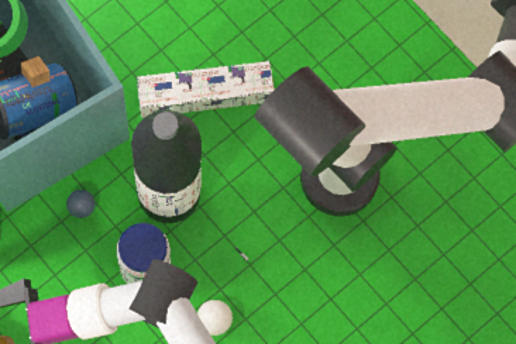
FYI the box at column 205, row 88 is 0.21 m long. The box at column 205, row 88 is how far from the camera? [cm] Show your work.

Physical size: about 21.0 cm (as stated)
Edge pixels: (140, 97), (272, 81)
Size in the image = sqrt((272 - 140)^2 + (97 - 81)^2) = 133 px
Focal length: about 1520 px
Depth = focal length * physical size / size in the image = 1520 * 21.0 / 133 = 240.0 cm
